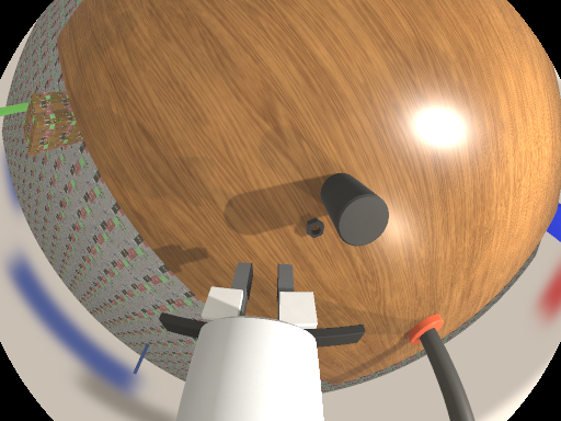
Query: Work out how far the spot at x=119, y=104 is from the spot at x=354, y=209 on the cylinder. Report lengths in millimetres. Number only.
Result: 250
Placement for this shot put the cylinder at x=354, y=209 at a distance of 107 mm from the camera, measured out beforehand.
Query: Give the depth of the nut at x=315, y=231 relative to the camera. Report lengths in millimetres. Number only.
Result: 177
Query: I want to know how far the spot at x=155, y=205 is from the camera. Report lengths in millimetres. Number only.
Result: 172
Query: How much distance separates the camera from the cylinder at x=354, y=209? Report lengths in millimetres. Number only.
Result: 107
